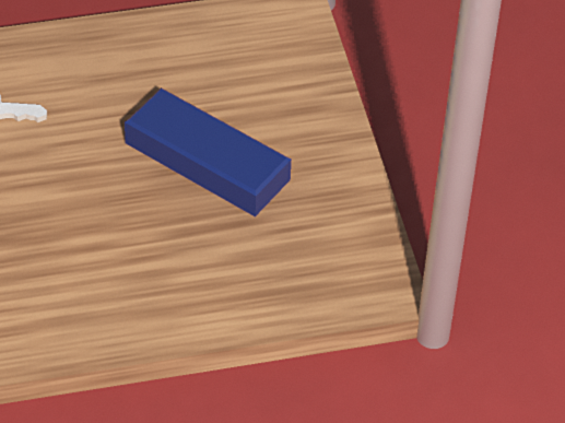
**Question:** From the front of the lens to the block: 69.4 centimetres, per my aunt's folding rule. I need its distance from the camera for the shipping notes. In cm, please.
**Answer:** 69.4 centimetres

